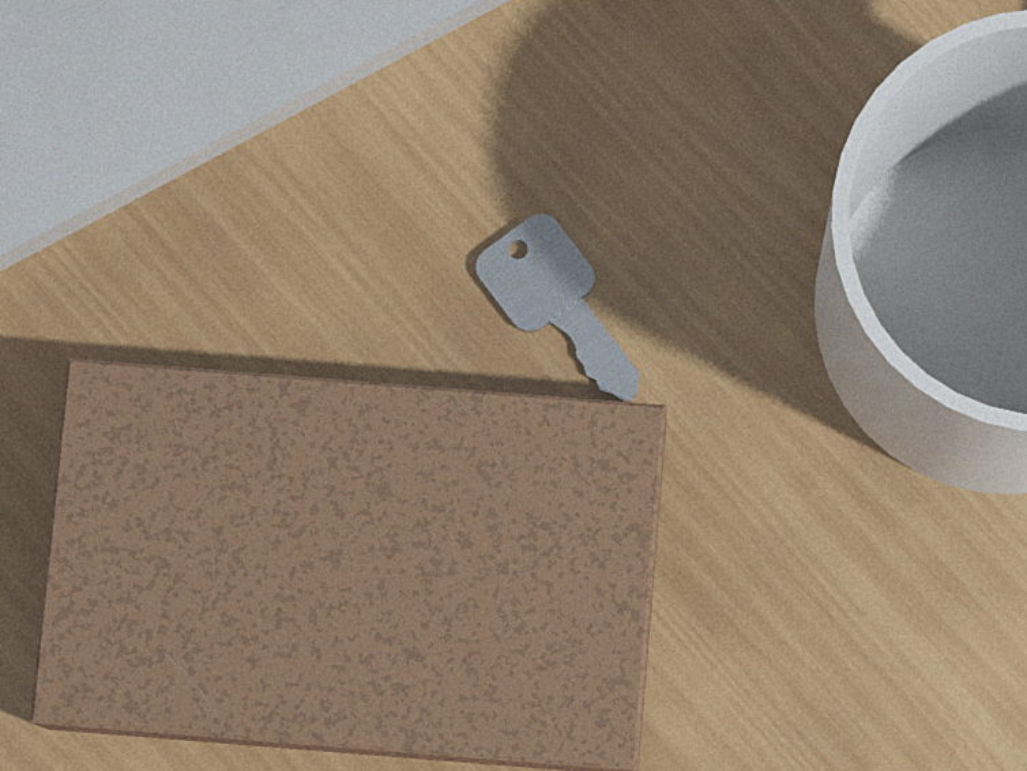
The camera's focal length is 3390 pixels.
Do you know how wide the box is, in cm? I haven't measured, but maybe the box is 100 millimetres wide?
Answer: Probably around 7.2 cm.
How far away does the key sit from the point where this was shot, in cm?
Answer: Estimated at 67.9 cm.
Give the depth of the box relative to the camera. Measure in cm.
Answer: Maybe 65.4 cm.
